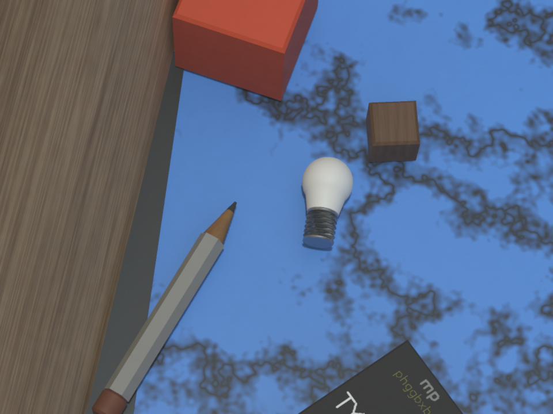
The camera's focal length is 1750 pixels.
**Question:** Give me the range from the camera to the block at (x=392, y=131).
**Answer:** About 0.656 metres.

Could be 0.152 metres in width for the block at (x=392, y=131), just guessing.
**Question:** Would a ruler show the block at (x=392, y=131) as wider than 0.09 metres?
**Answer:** No.

